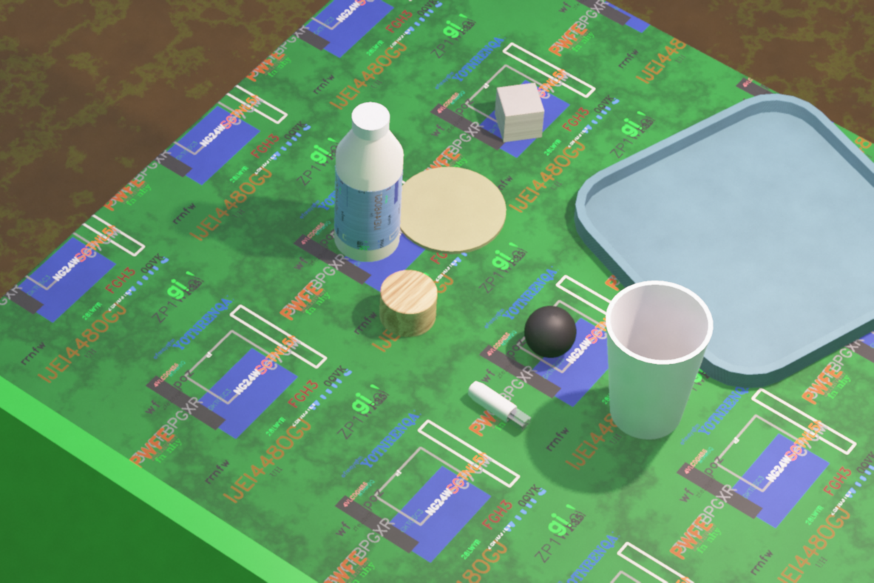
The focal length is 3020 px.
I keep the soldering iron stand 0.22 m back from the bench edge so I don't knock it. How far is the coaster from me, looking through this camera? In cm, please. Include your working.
True size ~ 8.9 cm
Edges: (401, 210), (505, 210)
Apparent size = 505 - 401 = 104 px
Distance from the camera = focal length * true size / apparent size = 3020 * 8.9 / 104 = 258.4 cm
